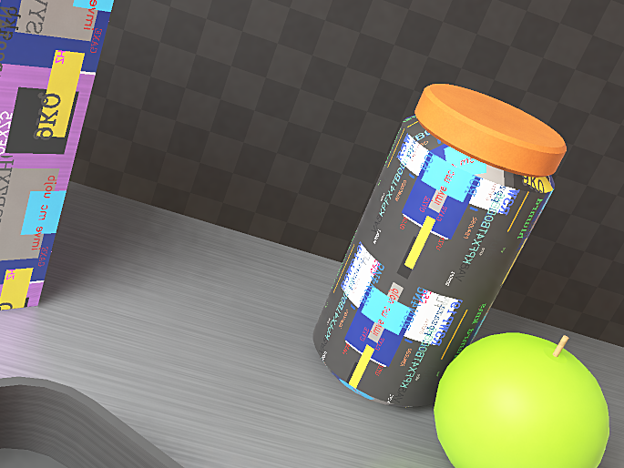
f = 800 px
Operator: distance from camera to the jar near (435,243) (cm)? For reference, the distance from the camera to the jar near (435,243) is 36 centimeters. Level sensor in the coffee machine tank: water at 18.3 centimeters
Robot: In camera coordinates, the jar near (435,243) has a depth of 36 centimeters.
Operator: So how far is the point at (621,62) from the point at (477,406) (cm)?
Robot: The point at (621,62) and the point at (477,406) are 30.4 centimeters apart.
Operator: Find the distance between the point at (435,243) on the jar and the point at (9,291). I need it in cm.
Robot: The straight-line distance between the point at (435,243) on the jar and the point at (9,291) is 19.3 centimeters.
